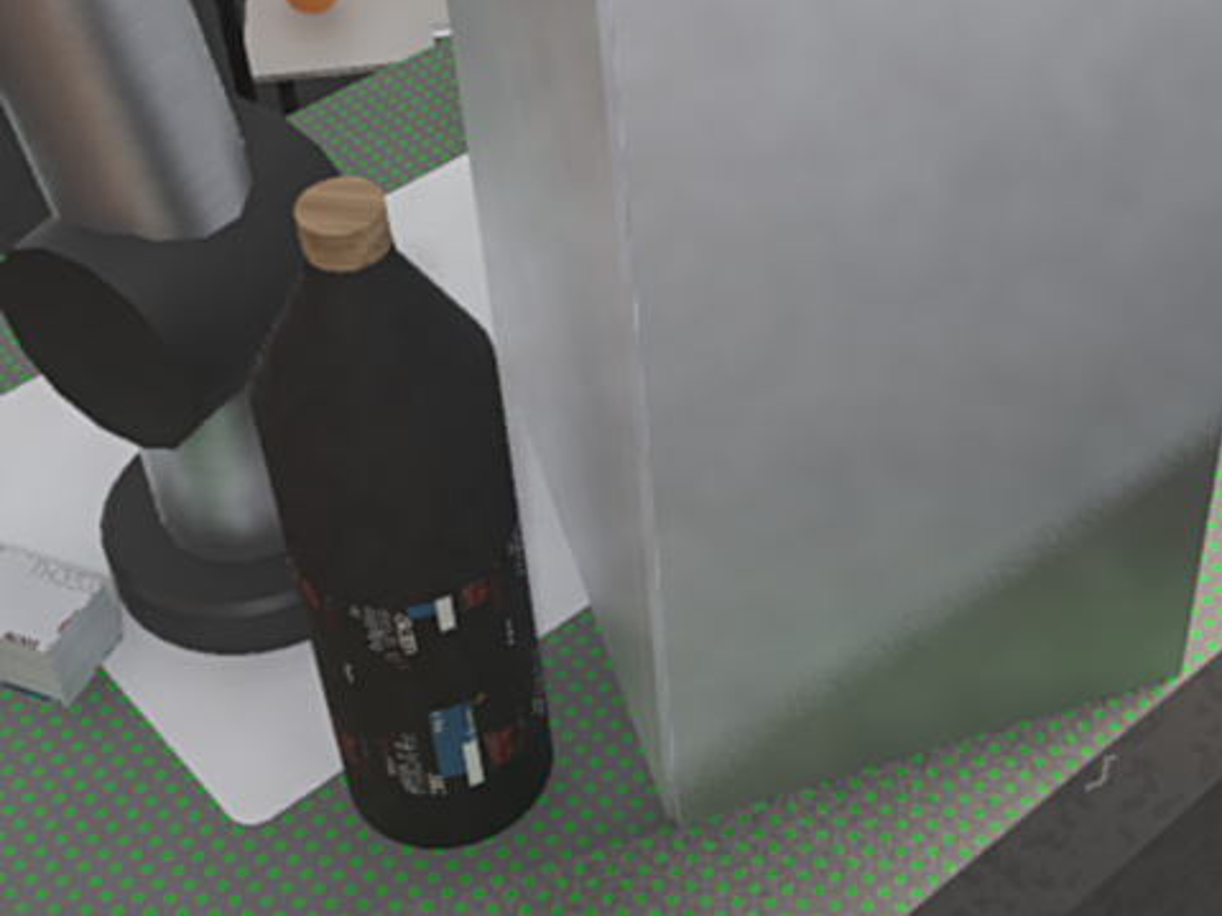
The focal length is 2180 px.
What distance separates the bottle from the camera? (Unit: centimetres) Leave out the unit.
77.3

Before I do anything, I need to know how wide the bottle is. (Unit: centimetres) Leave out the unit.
8.4

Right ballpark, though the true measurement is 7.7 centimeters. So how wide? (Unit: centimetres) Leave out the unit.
7.7

